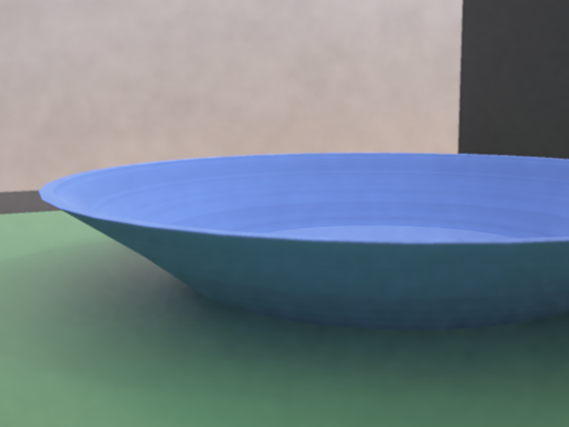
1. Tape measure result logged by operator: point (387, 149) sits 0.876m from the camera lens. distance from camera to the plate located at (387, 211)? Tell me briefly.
The camera is 0.333m from the plate located at (387, 211).
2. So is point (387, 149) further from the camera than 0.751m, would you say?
yes
